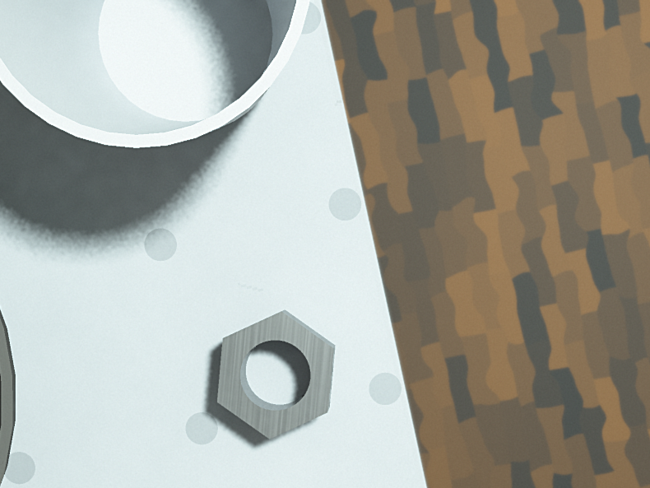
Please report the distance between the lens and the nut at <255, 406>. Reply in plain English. The camera sees the nut at <255, 406> at a depth of 37.8 cm.
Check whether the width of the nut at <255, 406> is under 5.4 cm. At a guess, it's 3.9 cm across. yes
